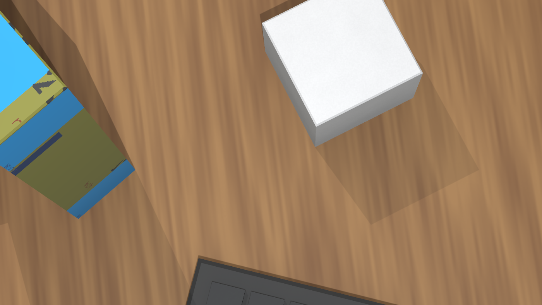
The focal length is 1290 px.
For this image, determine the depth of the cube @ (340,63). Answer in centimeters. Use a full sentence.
The depth of the cube @ (340,63) is 58.1 cm.

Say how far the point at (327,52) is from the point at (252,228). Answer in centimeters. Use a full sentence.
In the real scene, the point at (327,52) and the point at (252,228) are separated by 9.8 cm, point to point.

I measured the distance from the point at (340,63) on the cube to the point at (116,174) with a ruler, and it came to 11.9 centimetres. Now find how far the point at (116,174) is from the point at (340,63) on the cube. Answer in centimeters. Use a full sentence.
Measured point to point, the point at (340,63) on the cube and the point at (116,174) are 11.9 cm apart.

